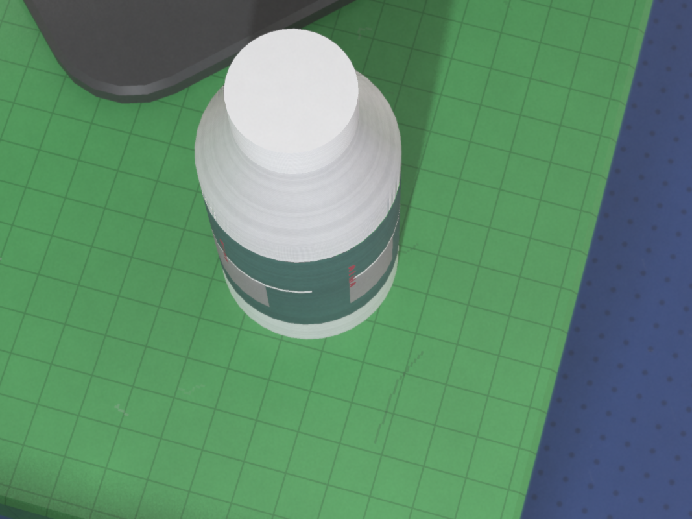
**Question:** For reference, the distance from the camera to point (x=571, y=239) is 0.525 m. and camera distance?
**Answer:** 0.525 m.

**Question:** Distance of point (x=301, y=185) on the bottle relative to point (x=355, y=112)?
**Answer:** Approximately 0.023 m.

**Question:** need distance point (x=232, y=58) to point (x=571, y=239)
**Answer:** Approximately 0.111 m.

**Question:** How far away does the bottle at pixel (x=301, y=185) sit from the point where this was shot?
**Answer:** Approximately 0.426 m.

